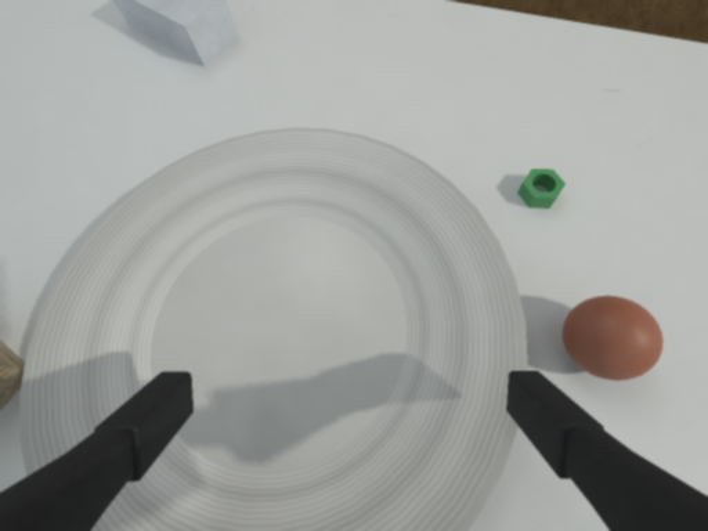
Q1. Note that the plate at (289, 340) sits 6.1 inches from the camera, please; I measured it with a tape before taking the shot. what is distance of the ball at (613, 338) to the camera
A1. 4.8 inches.

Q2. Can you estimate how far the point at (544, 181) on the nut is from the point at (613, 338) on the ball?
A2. 3.3 inches.

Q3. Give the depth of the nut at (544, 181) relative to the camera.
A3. 7 inches.

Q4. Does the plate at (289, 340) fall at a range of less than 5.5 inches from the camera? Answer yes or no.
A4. No.

